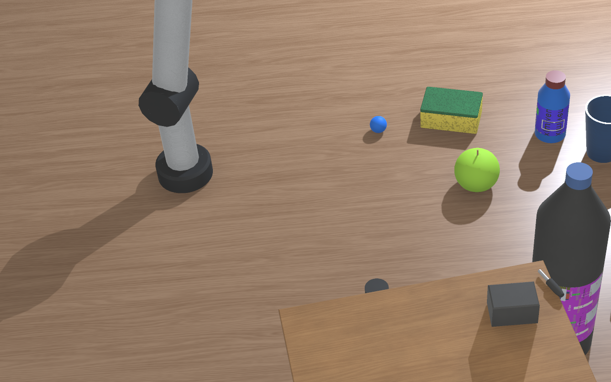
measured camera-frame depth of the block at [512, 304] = 116 centimetres
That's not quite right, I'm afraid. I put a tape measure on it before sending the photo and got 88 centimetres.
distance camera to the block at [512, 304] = 88 centimetres
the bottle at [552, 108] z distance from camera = 134 centimetres
